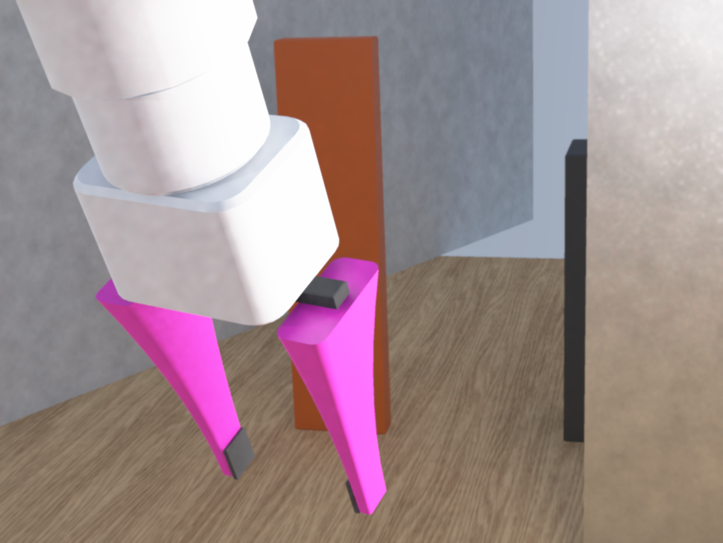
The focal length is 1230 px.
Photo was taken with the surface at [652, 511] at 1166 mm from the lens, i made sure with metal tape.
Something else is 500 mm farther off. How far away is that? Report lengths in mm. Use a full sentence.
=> Going by the figure you gave, it's 1666 mm.
